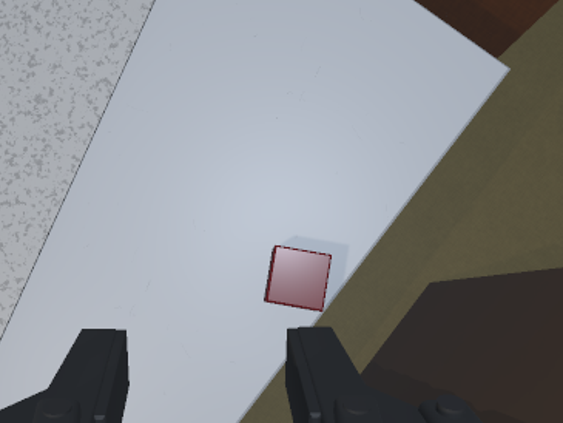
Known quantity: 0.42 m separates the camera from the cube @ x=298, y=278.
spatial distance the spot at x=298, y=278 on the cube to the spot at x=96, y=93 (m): 0.2
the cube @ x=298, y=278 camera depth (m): 0.42
